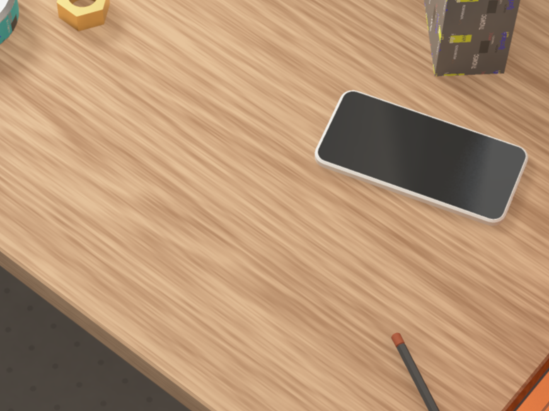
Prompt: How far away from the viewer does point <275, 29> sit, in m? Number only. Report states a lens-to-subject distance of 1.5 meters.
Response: 1.5

